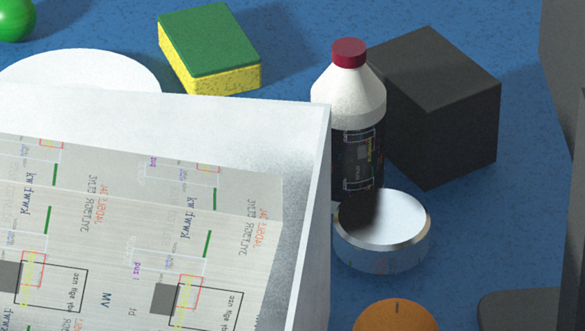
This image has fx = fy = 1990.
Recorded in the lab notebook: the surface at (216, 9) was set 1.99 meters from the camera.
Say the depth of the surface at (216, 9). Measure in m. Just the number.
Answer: 1.99
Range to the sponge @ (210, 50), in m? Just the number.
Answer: 1.93
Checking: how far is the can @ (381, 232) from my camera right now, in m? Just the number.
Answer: 1.72
